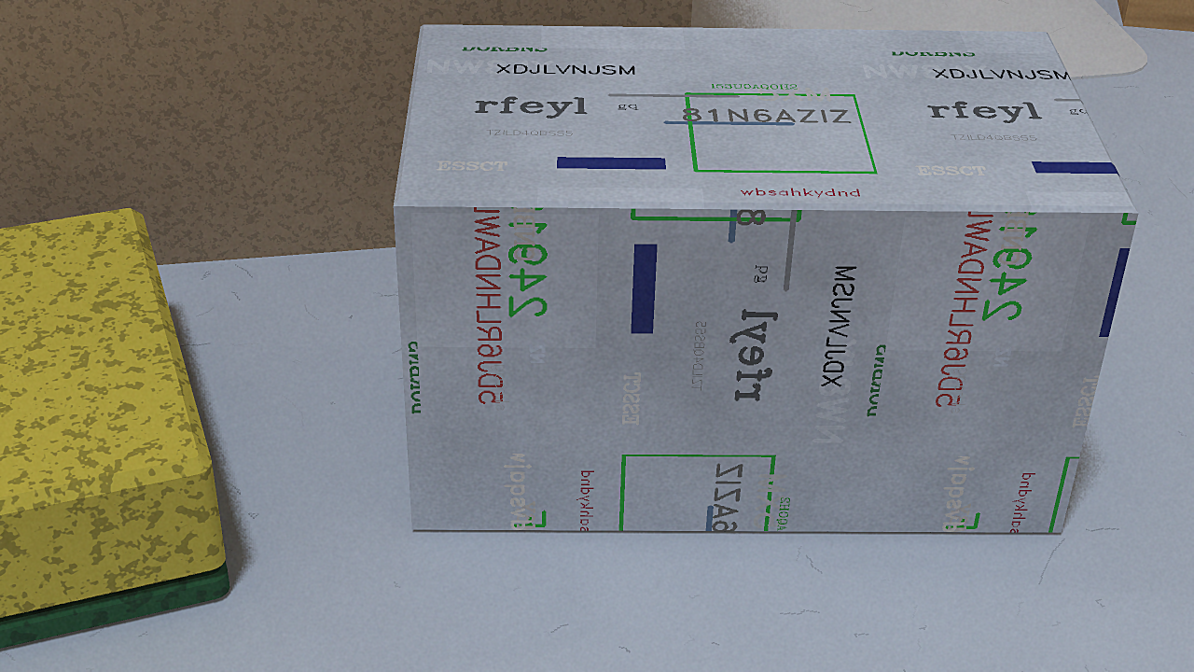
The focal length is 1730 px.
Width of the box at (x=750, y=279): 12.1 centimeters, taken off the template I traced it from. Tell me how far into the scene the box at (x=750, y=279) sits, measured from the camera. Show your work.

Physical span = 12.1 cm (given)
Endpoints: (397, 277), (1121, 281)
Apparent span = √((1121 − 397)² + (281 − 277)²) = 724 px
Distance from the camera = focal length × physical span / apparent span = 1730 × 12.1 / 724 = 28.9 cm
